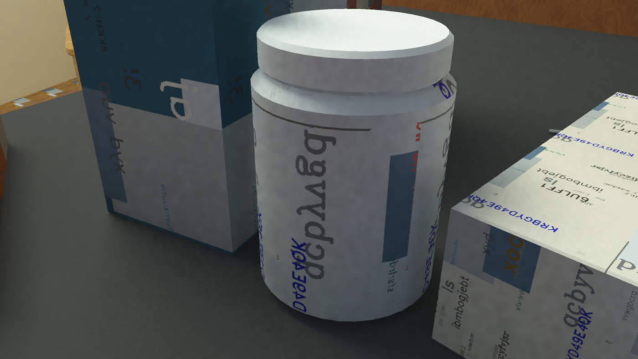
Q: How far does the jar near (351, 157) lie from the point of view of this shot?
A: I'd say 18.3 cm.
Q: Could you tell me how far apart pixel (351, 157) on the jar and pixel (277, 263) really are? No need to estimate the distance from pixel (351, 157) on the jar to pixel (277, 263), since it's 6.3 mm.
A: 6.3 mm can't be right. It looks like about 6.3 cm.
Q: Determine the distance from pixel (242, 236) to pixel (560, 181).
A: Roughly 14.9 cm in a straight line.
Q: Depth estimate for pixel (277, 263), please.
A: I'd say 22.1 cm.
